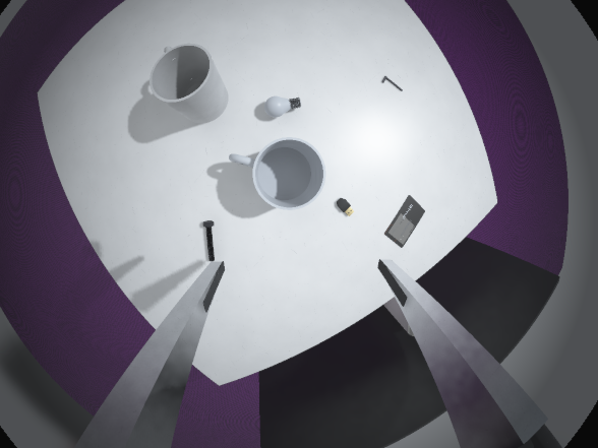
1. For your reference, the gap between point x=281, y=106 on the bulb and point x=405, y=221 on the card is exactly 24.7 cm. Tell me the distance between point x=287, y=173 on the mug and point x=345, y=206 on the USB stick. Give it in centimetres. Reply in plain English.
9 cm
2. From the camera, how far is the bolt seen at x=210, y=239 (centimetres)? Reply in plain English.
The camera is 27.5 cm from the bolt seen at x=210, y=239.
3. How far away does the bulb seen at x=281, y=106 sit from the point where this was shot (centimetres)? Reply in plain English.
Depth: 23.6 cm.
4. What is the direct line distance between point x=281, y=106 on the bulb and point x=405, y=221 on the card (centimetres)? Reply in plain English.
Straight line: 24.7 cm.
